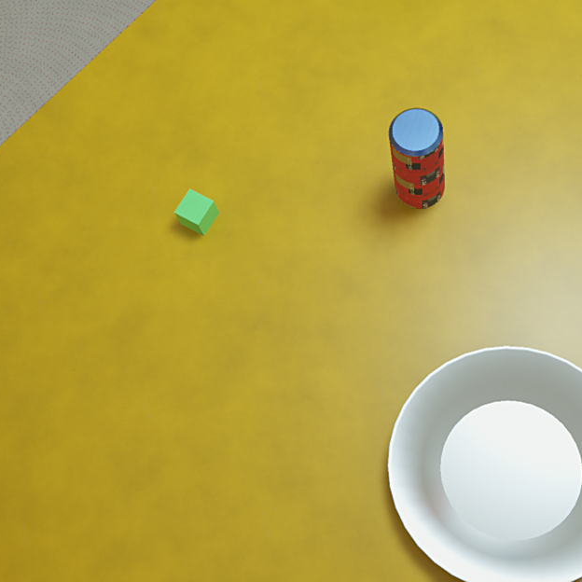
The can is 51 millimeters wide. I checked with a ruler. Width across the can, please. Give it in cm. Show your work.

True size ≈ 5.1 cm, as given
Answer: 5.1 cm
